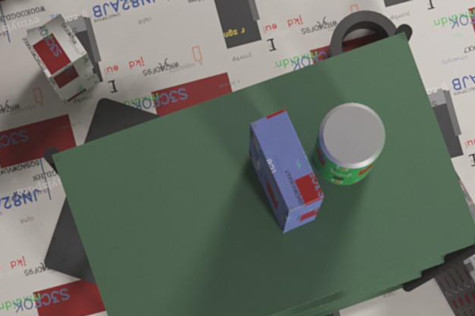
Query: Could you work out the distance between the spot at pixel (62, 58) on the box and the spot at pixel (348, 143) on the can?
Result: about 74 cm
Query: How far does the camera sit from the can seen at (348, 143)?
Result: about 138 cm
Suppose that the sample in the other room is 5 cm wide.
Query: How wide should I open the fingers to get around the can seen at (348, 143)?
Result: about 6 cm
